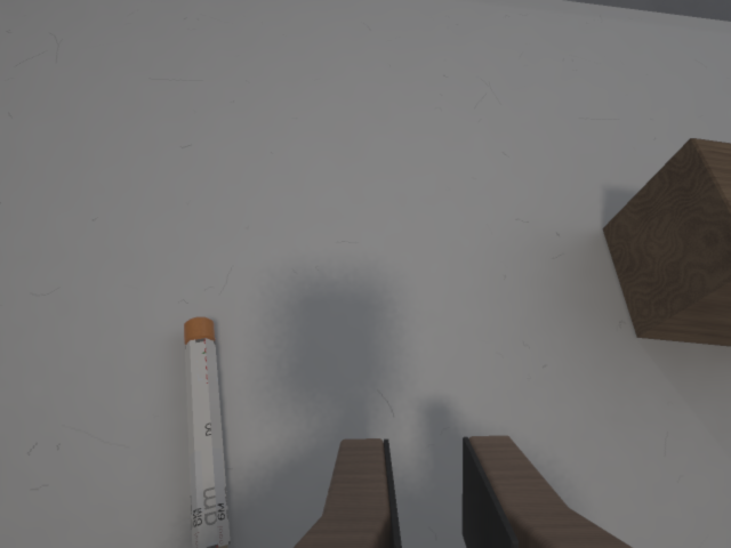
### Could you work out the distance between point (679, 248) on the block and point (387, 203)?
11.7cm

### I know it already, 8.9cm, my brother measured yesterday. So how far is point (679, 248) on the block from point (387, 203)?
8.9cm

